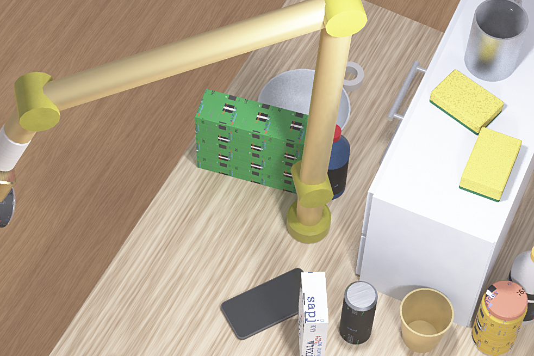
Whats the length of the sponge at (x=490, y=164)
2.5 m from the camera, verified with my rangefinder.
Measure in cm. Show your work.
Depth ≈ 250.0 cm (as stated)
Endpoints: (477, 195), (502, 133)
Size in pixels = sqrt((502 - 477)^2 + (195 - 133)^2) = 67 px
Focal length ≈ 1360 px
Physical size = depth * size in pixels / focal length = 250.0 * 67 / 1360 = 12.3 cm
